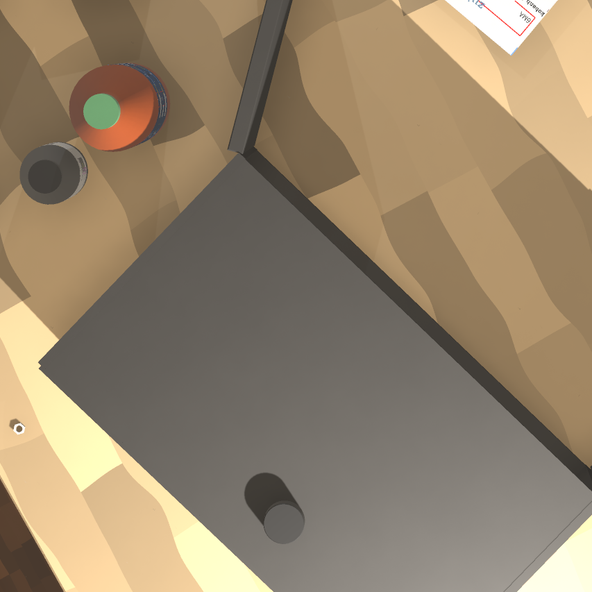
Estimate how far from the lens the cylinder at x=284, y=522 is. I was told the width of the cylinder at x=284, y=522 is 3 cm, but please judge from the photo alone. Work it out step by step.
True size ≈ 3.5 cm
Edges: (264, 522), (304, 522)
Size in pixels = 304 - 264 = 40 px
Focal length ≈ 3710 px
Distance from the camera = focal length × true size / size in pixels = 3710 × 3.5 / 40 = 324.6 cm
